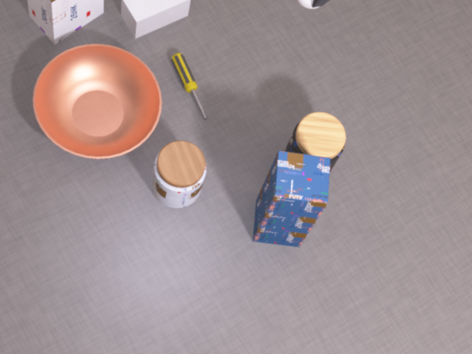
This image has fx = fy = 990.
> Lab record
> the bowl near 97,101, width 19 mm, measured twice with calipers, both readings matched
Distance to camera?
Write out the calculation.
19 mm can't be right, so I'll go by the picture.
Real size: about 18.9 cm
Edge pixels: (33, 101), (161, 101)
Size in the image = 161 - 33 = 128 px
Depth = focal length * real size / size in the image = 990 * 18.9 / 128 = 146.2 cm
